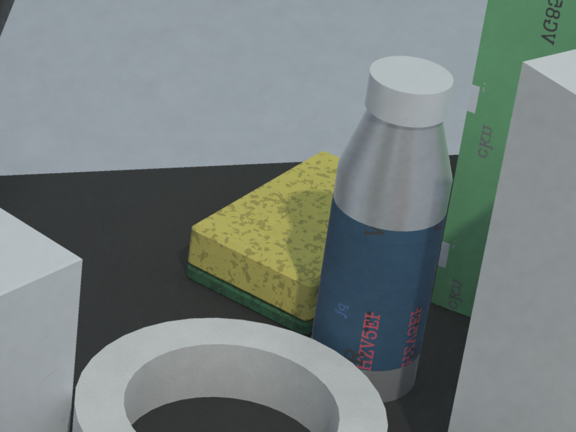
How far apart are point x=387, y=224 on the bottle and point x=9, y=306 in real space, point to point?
Roughly 14.3 centimetres.
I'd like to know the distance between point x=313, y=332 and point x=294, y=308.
Roughly 2.6 centimetres.
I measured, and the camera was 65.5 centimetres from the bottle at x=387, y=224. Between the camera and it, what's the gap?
65.5 centimetres.
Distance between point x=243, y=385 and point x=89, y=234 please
Roughly 12.3 centimetres.
